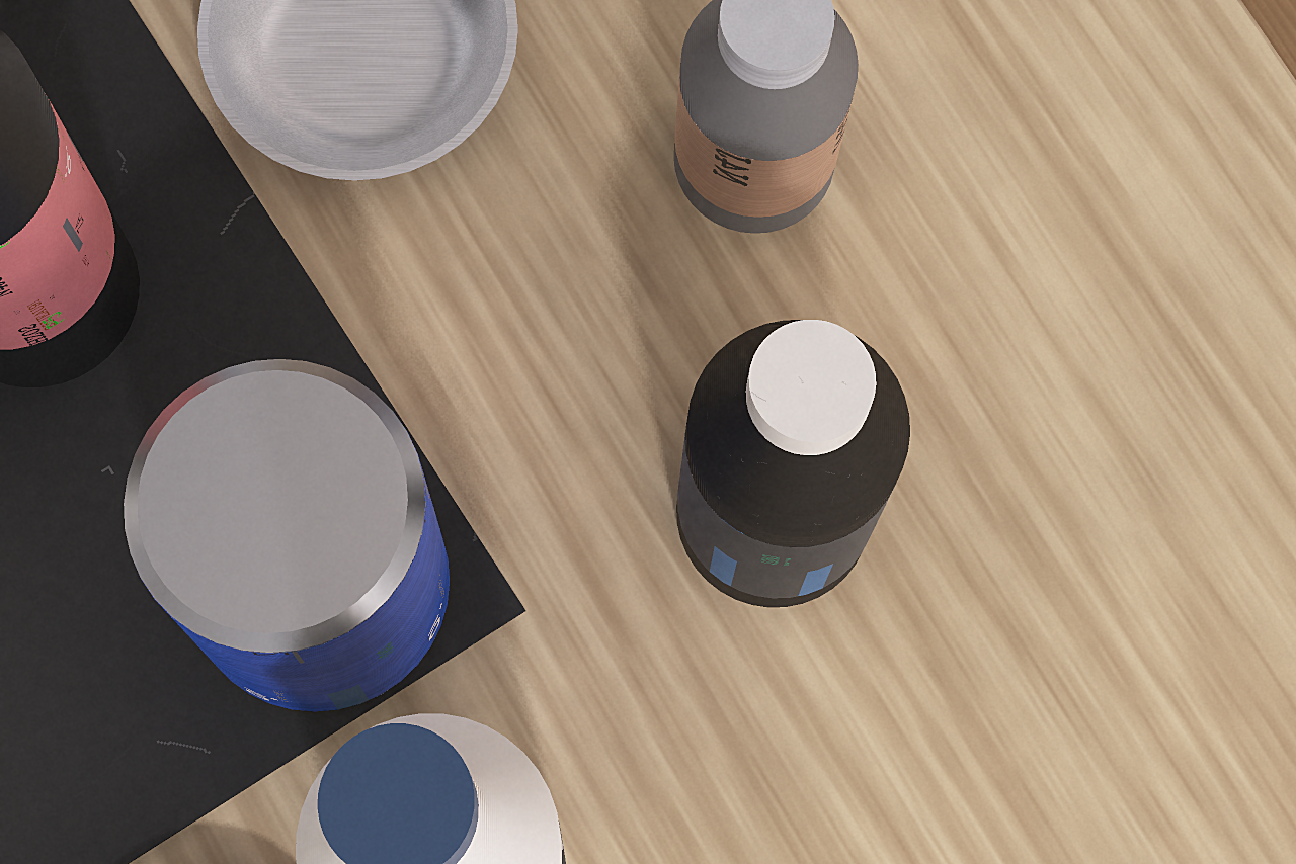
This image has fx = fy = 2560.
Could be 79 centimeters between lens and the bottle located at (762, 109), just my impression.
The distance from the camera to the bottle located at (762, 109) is 68.3 centimeters.
